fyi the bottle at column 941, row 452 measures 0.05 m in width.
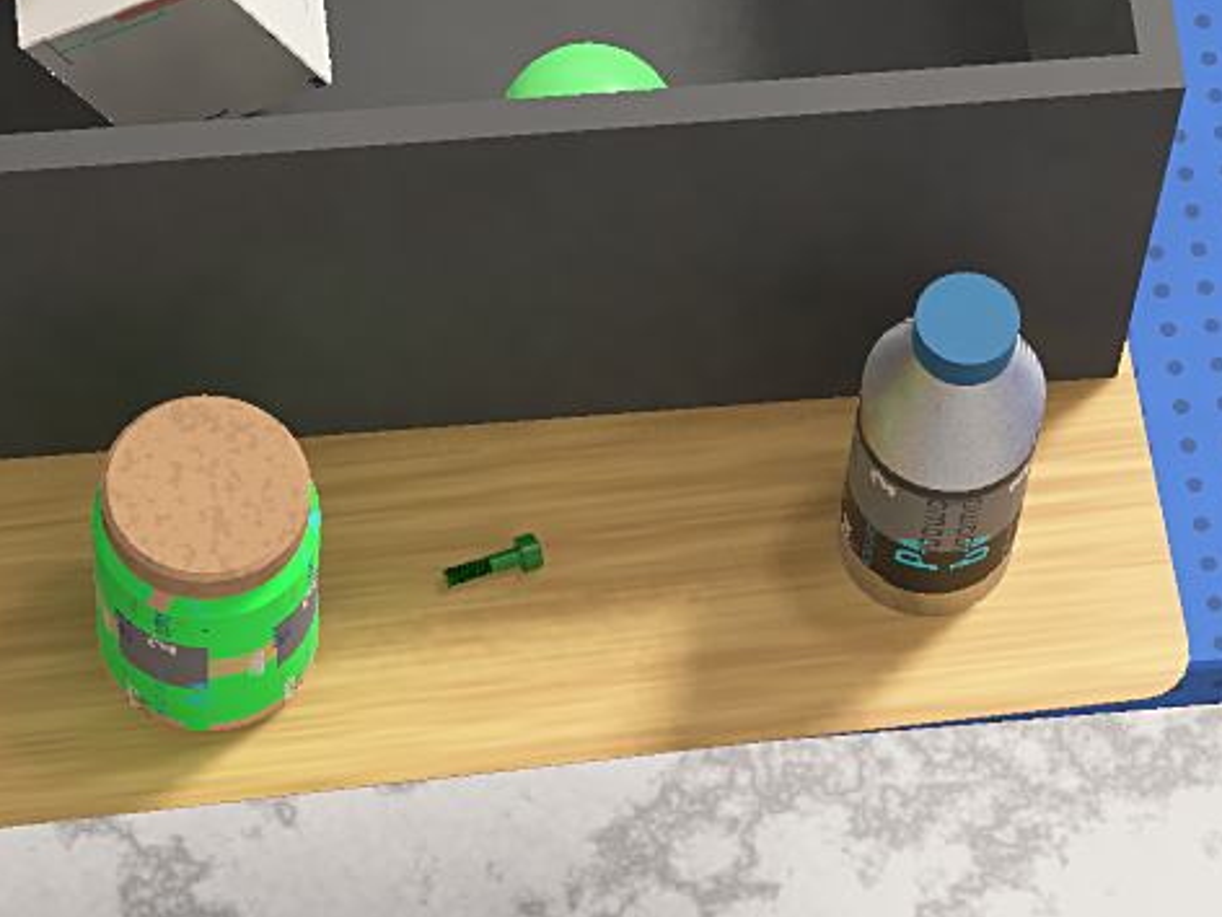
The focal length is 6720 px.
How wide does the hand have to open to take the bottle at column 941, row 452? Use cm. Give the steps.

Actual span ≈ 5.0 cm (your figure)
There's nothing to calculate: the width is 5.0 cm.
